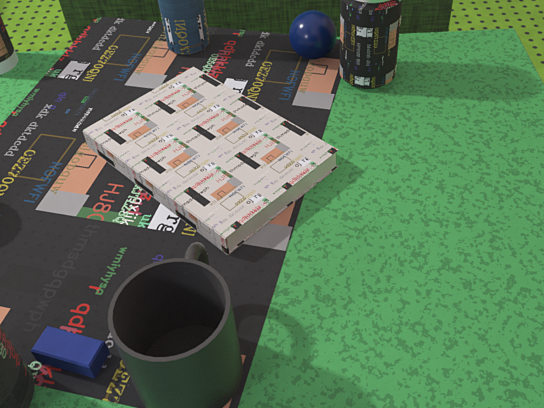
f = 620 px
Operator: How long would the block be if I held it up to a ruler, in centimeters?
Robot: Looks like 5.3 centimetres.
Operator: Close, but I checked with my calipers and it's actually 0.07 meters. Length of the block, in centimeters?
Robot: Based on your figure, 7 centimetres.
